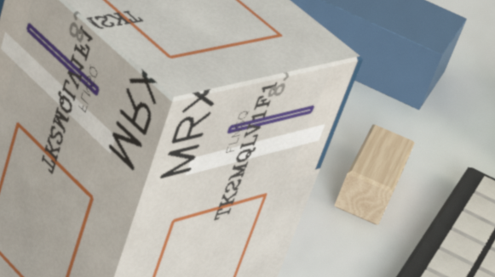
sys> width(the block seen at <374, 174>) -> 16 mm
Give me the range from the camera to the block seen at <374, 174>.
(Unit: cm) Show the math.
Physical span ≈ 1.6 cm (as stated)
Edges: (352, 164), (396, 184)
Span in pixels = sqrt((396 - 352)^2 + (184 - 164)^2) = 48 px
Focal length ≈ 1740 px
Distance from the camera = focal length * physical span / span in pixels = 1740 * 1.6 / 48 = 58.0 cm
